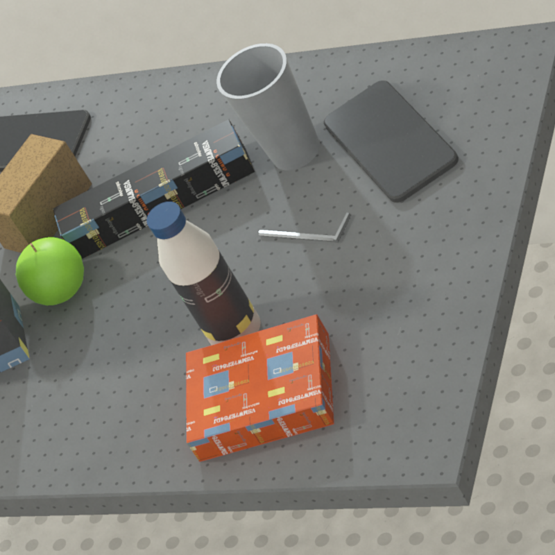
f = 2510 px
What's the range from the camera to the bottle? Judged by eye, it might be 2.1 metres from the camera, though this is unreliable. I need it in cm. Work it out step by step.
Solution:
Actual size ~ 4.8 cm
Endpoints: (175, 288), (223, 258)
Size in pixels = sqrt((223 - 175)**2 + (288 - 258)**2) = 57 px
Depth = focal length * actual size / size in pixels = 2510 * 4.8 / 57 = 211.4 cm
